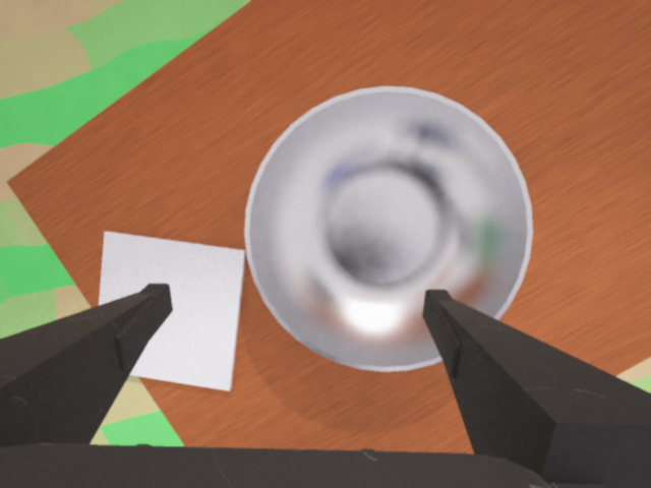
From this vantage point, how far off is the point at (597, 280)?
253mm
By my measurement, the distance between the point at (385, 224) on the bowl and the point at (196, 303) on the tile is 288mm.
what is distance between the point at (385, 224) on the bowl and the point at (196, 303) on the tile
288mm
